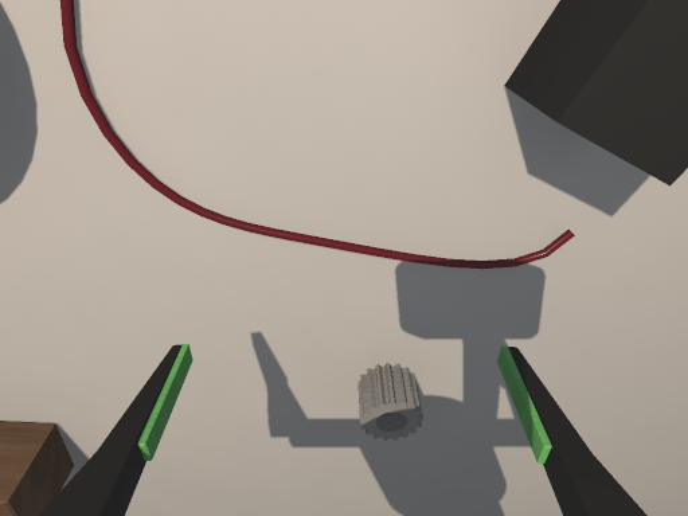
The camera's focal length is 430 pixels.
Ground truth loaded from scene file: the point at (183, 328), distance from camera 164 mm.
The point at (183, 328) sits 164 mm from the camera.
